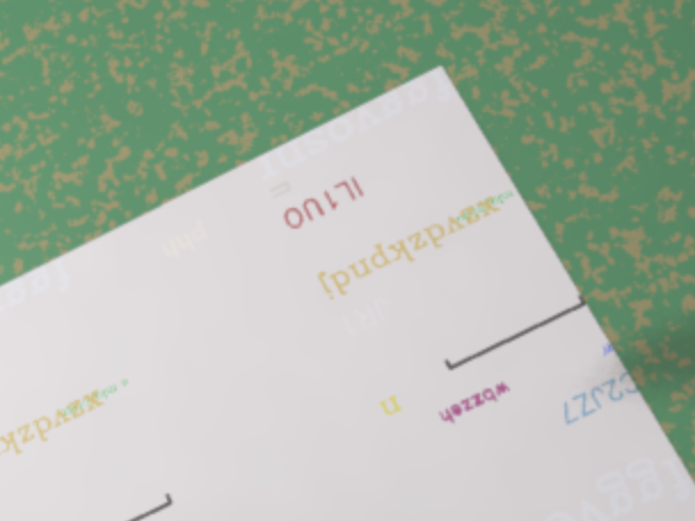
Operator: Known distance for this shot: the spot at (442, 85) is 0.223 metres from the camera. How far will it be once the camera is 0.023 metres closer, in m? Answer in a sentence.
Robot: It works out to 0.2 metres.
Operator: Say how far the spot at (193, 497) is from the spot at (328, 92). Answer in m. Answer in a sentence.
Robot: From the spot at (193, 497) to the spot at (328, 92) it is 0.12 metres.
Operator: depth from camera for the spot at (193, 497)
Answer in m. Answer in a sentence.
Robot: In camera coordinates, the spot at (193, 497) has a depth of 0.19 metres.
